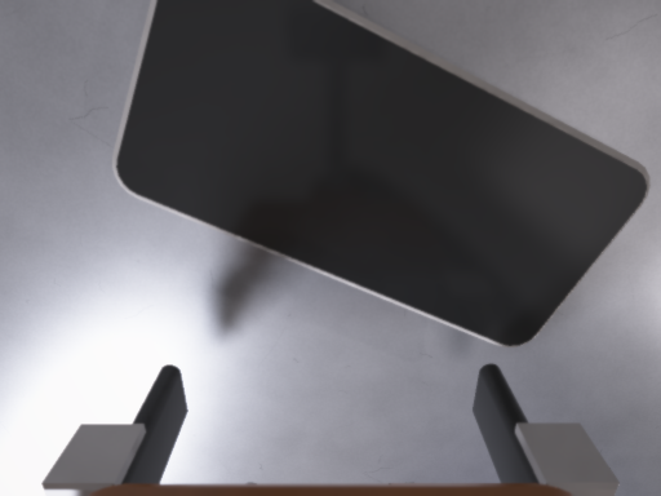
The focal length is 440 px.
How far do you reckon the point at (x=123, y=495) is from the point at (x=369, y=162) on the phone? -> 9.7 centimeters.
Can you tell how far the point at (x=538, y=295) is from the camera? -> 14 centimeters.
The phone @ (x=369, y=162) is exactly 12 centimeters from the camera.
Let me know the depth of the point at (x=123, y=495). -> 8.4 centimeters.
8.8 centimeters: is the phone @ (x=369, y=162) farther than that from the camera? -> Yes.
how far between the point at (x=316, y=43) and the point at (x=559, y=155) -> 7.1 centimeters.
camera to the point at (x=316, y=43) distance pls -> 10.8 centimeters.
